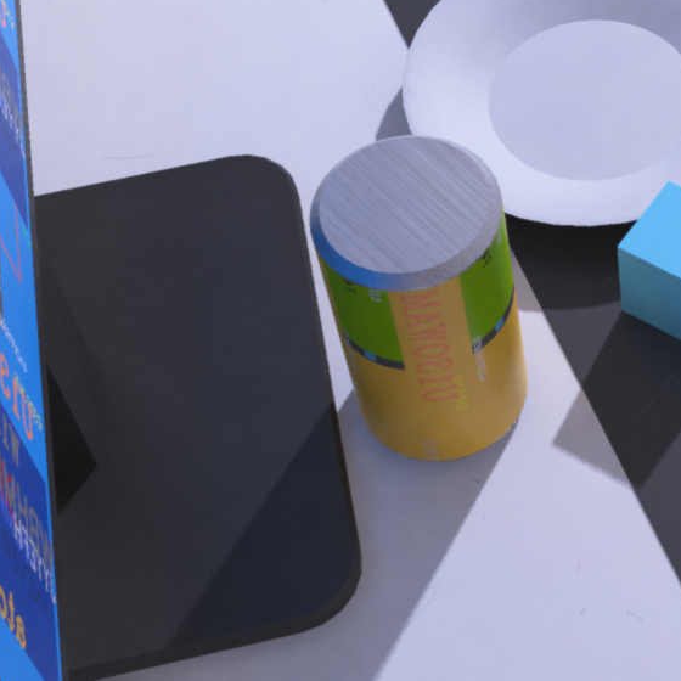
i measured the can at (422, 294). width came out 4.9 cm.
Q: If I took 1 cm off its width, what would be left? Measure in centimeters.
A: 3.9
